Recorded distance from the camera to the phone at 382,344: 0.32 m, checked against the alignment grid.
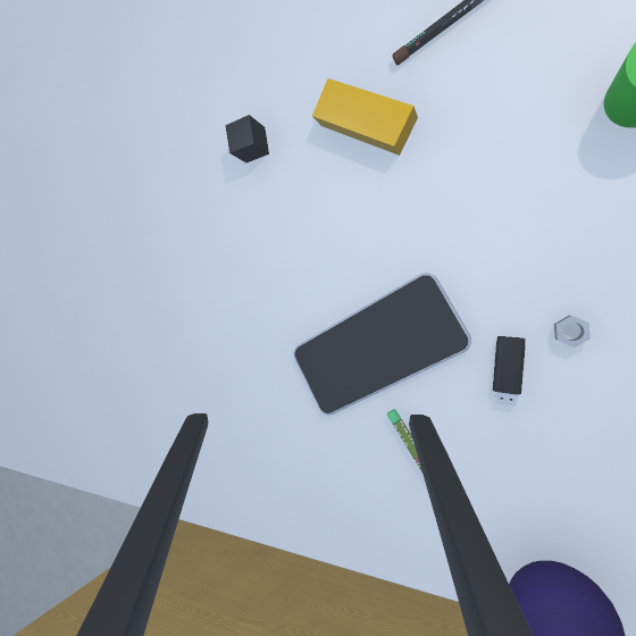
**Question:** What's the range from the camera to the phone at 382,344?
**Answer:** 0.32 m

